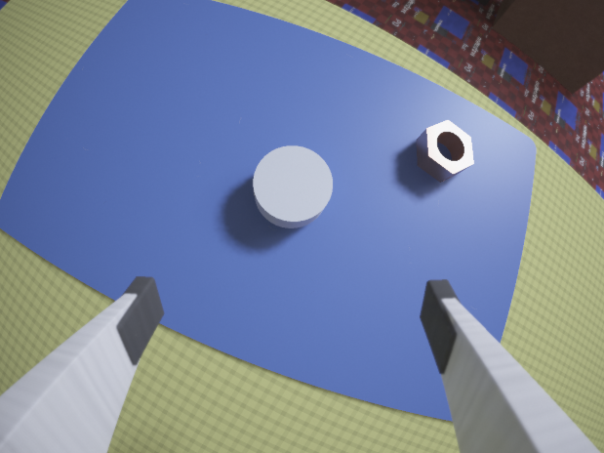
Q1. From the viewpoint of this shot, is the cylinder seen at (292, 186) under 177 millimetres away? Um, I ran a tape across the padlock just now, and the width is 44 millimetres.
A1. No.

